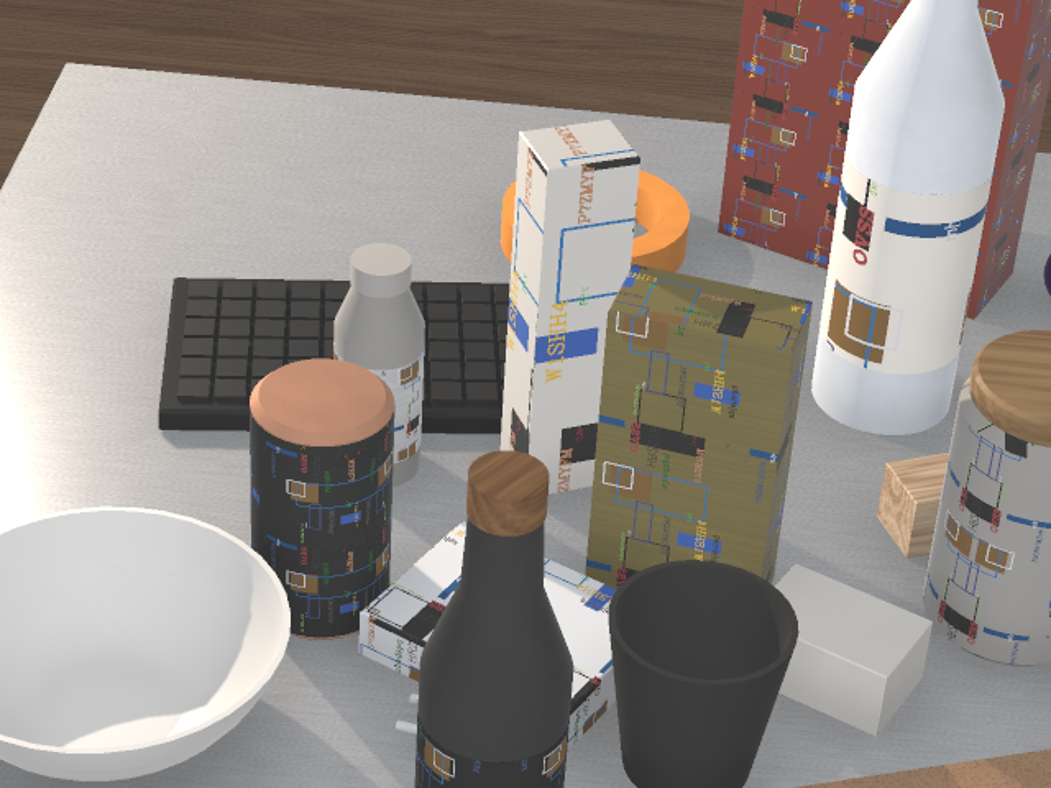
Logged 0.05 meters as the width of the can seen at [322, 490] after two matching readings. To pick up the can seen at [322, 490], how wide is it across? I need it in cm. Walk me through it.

True size ~ 5.0 cm (from the question)
So the width is 5.0 cm.
